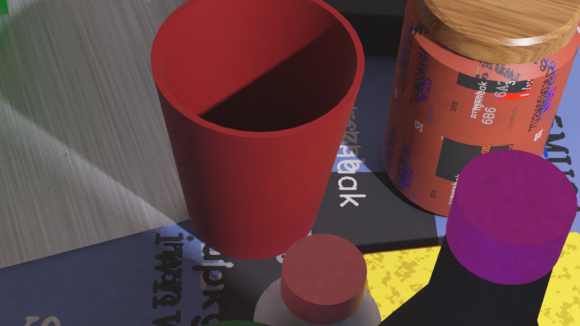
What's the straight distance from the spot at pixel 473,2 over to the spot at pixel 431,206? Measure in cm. 11.5 centimetres
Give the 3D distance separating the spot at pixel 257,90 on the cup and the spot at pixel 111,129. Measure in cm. 8.8 centimetres
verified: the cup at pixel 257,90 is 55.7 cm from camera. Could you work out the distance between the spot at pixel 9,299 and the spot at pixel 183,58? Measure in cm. 13.6 centimetres
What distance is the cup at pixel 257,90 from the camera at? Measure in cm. 55.7 centimetres
